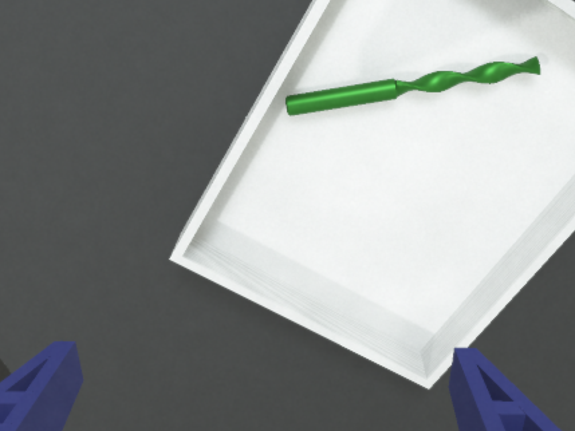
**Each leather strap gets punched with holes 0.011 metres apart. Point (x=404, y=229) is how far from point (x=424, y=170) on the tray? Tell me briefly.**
The Euclidean distance from point (x=424, y=170) on the tray to point (x=404, y=229) measures 0.026 metres.

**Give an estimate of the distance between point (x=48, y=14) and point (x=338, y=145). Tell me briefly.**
Taking depth into account, point (x=48, y=14) and point (x=338, y=145) are 0.112 metres apart.

